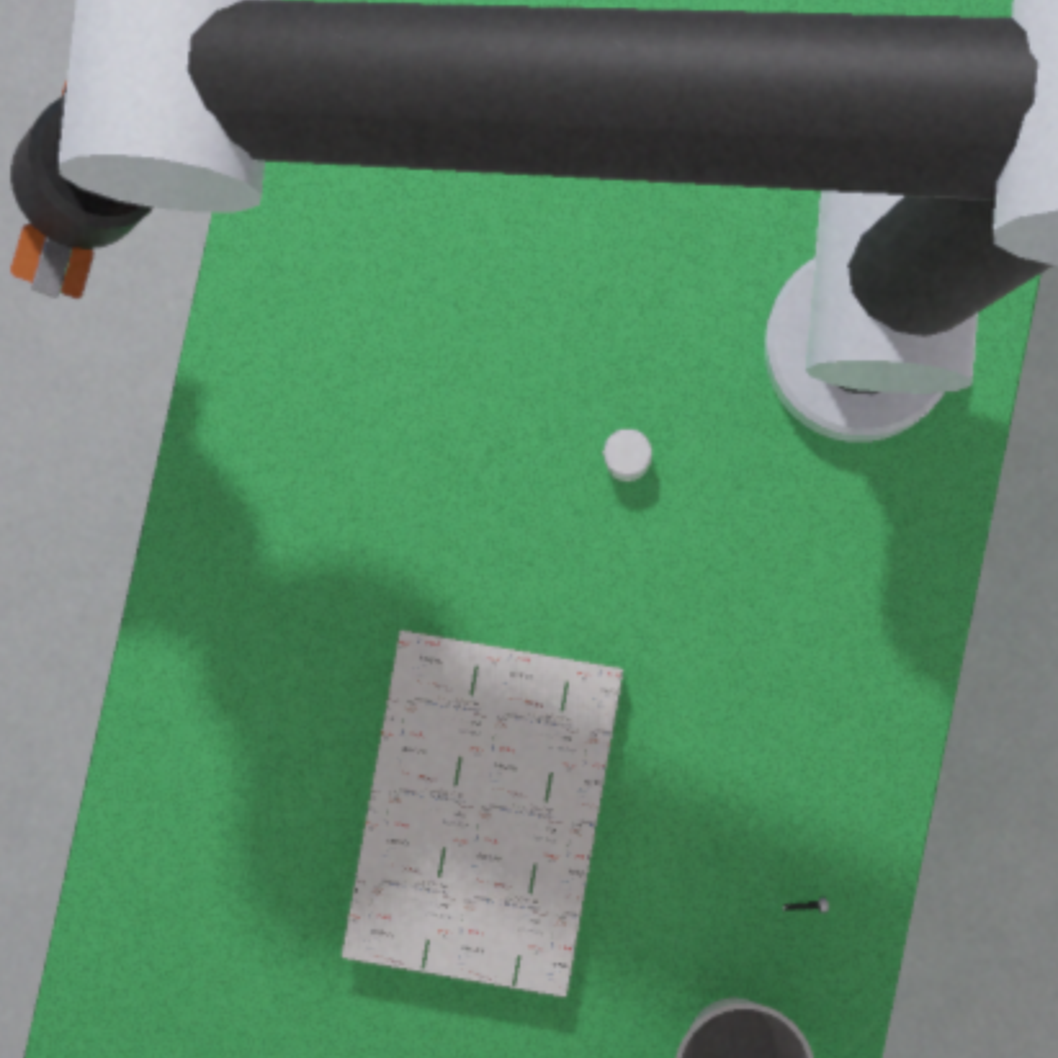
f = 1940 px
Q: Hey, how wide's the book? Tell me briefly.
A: About 0.14 metres across.
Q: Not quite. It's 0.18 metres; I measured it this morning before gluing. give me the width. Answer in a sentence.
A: That's given as 0.18 metres.
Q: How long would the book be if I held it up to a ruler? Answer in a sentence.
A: It's 0.27 metres long.
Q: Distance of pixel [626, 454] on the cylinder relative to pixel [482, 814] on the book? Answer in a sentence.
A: I get 0.31 metres.
